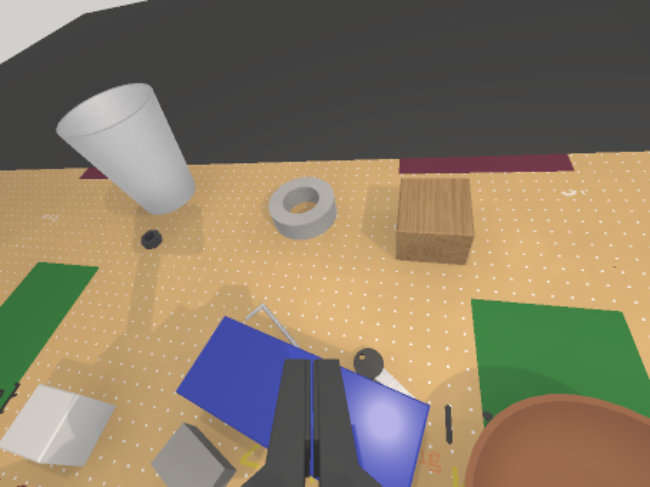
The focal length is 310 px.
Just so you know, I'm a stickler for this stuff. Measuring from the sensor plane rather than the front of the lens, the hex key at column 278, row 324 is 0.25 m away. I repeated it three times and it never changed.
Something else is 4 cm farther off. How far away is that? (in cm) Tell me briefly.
That comes to 29 cm.
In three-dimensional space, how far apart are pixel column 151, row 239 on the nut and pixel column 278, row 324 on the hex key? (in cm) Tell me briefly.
Straight line: 17.8 cm.
